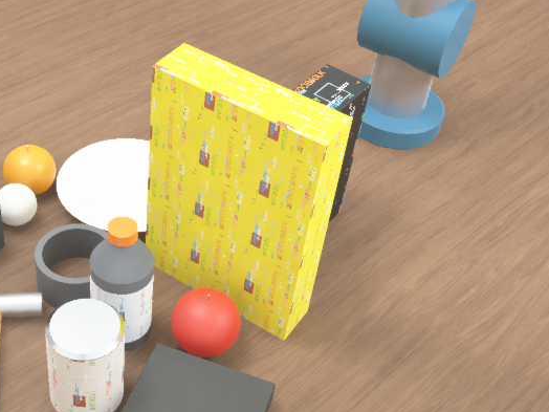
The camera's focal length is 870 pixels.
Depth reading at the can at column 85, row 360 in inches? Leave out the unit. 30.9
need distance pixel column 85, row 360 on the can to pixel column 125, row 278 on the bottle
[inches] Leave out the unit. 3.9
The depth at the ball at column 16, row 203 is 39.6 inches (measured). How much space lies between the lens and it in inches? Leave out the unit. 39.6
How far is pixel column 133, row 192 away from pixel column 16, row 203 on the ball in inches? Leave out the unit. 6.2
